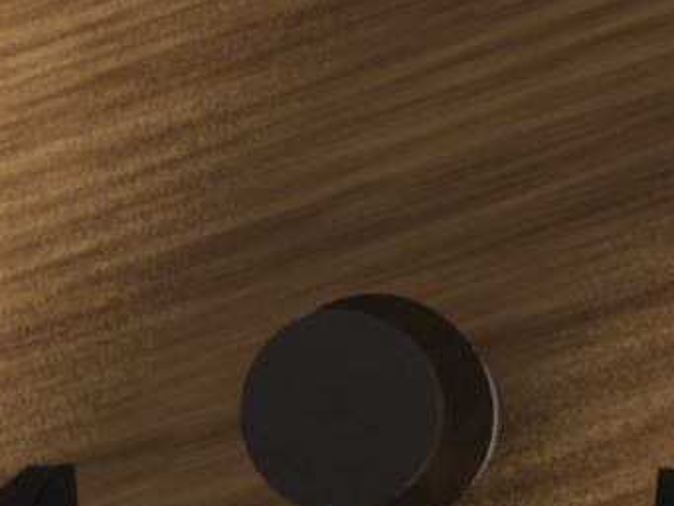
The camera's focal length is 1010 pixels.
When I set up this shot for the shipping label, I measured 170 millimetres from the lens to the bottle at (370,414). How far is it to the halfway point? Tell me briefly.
That would be 85 millimetres.
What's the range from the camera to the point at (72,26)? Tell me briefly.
The point at (72,26) is at a depth of 339 millimetres.
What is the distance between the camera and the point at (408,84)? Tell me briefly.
Along the camera's viewing axis, the point at (408,84) is 314 millimetres out.
